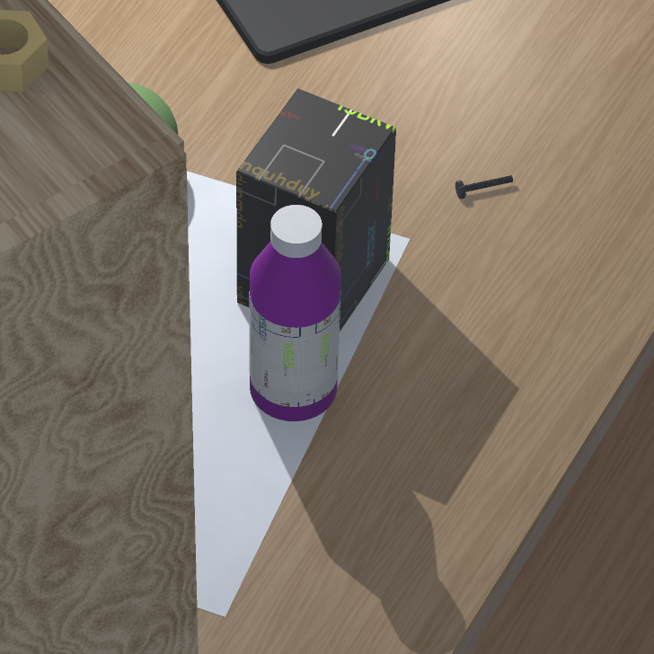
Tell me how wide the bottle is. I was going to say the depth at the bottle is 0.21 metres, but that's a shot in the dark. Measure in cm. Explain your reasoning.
Depth ≈ 184.8 cm
Edges: (250, 313), (340, 313)
Span in pixels = 340 − 250 = 90 px
Focal length ≈ 3090 px
Actual span = depth × span in pixels ÷ focal length = 184.8 × 90 ÷ 3090 = 5.4 cm
